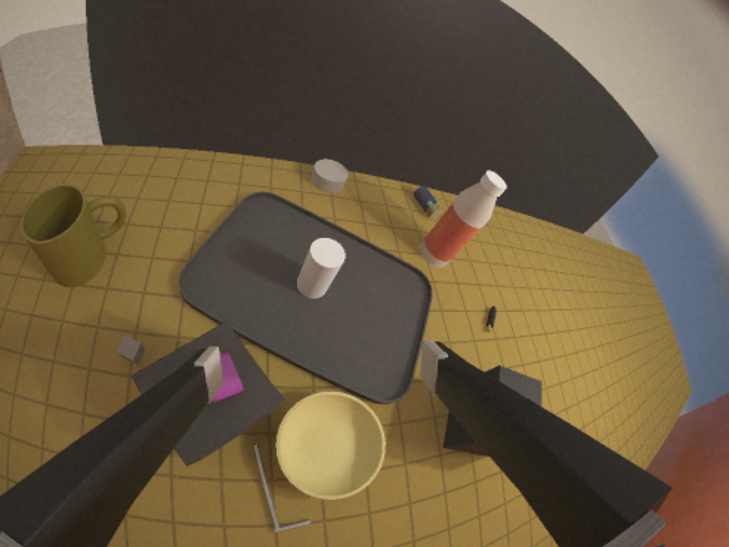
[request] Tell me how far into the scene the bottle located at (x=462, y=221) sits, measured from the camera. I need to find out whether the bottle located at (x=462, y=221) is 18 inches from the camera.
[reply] 14.3 inches
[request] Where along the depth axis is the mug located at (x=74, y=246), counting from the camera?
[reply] 7.5 inches
